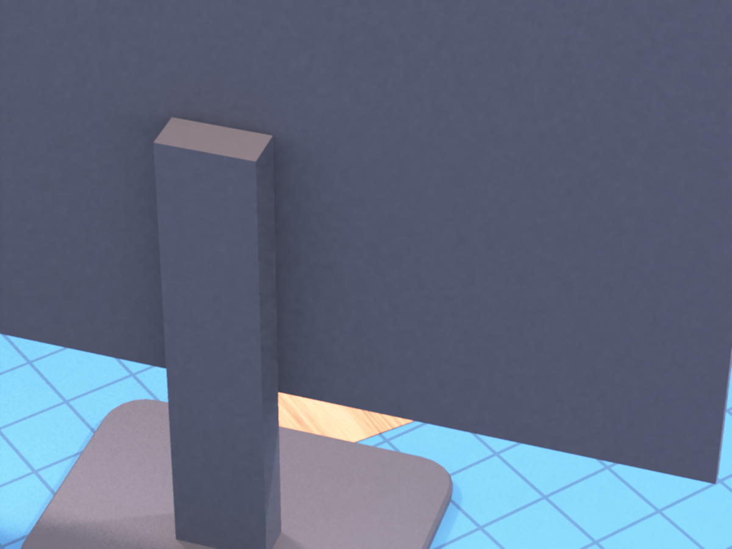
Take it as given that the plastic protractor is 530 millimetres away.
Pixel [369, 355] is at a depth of 1296 millimetres.
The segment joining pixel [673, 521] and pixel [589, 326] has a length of 221 millimetres.
